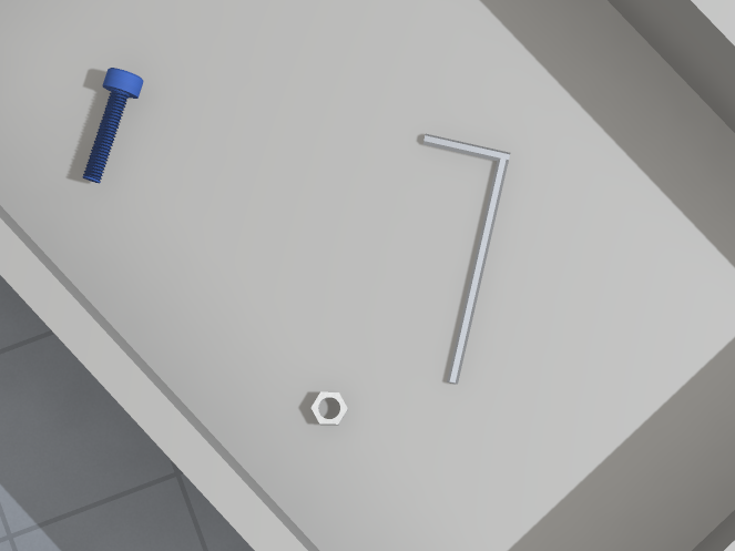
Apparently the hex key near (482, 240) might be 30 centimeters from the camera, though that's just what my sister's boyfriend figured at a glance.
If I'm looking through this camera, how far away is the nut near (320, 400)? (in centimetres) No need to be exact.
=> 67 centimeters.
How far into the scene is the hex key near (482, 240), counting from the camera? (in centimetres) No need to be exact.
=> 68 centimeters.
